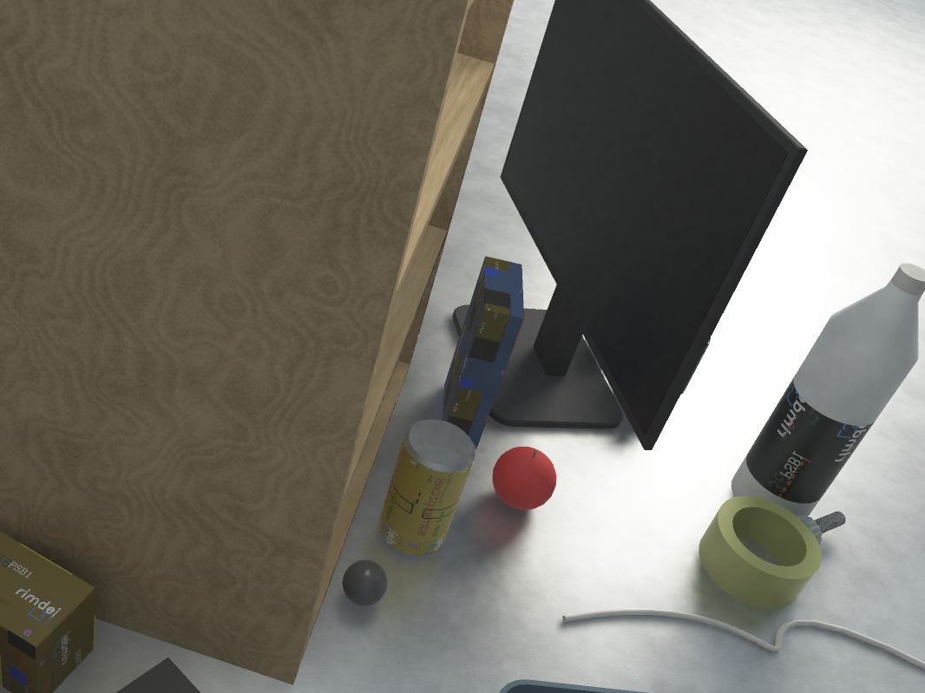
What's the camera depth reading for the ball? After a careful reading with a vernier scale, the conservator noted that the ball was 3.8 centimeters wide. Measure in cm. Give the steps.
Real size ≈ 3.8 cm (your figure)
Edges: (343, 582), (387, 582)
Apparent size = 387 − 343 = 44 px
Focal length ≈ 960 px
Depth = focal length × real size ÷ apparent size = 960 × 3.8 ÷ 44 = 82.9 cm
